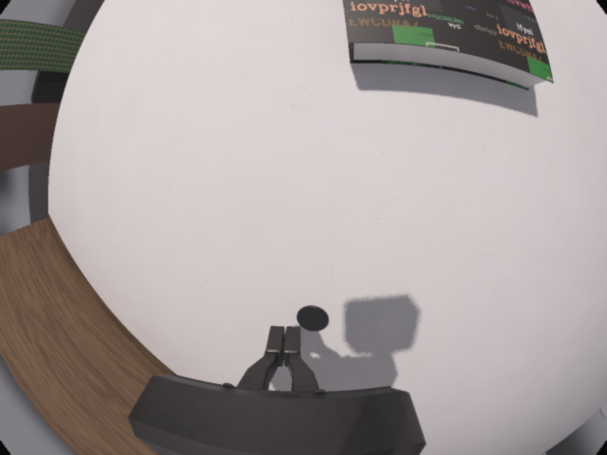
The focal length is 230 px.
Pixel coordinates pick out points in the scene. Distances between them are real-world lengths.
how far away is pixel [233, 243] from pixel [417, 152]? It's about 13 cm.
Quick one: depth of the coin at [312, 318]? Around 15 cm.
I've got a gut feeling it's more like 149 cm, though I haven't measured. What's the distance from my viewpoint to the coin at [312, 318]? Depth: 15 cm.
